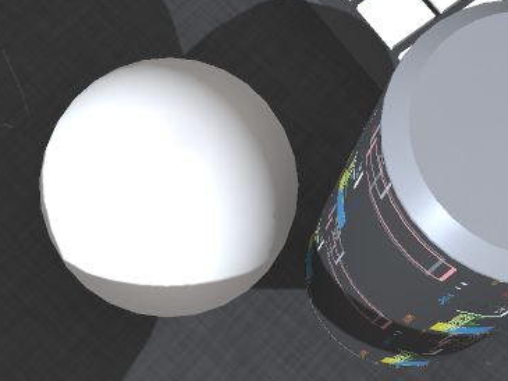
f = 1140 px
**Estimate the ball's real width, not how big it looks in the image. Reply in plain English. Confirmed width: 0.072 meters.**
The answer is 0.072 meters.

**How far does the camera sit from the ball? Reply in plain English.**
That's 0.298 meters.

